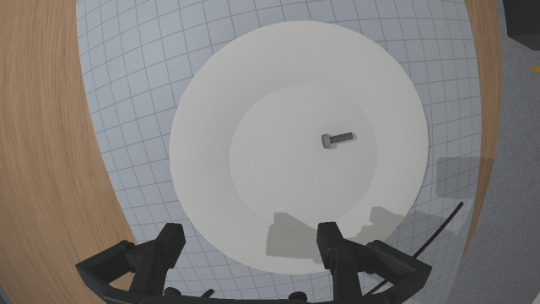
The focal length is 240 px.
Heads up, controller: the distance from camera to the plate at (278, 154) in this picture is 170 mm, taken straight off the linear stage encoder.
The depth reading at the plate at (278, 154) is 170 mm.
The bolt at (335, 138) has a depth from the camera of 160 mm.
